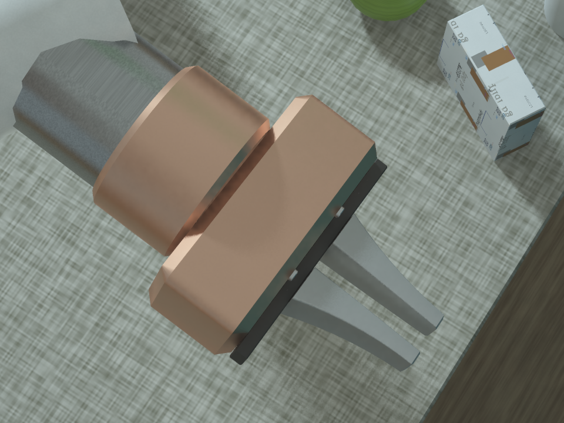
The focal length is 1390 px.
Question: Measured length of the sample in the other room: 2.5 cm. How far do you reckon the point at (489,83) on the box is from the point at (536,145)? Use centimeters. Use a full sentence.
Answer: In the real scene, the point at (489,83) on the box and the point at (536,145) are separated by 8.5 cm, point to point.

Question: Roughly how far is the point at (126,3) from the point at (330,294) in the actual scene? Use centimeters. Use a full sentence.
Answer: The Euclidean distance from the point at (126,3) to the point at (330,294) measures 50.8 cm.

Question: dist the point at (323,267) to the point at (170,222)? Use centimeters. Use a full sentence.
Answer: The distance from the point at (323,267) to the point at (170,222) is 41.6 cm.

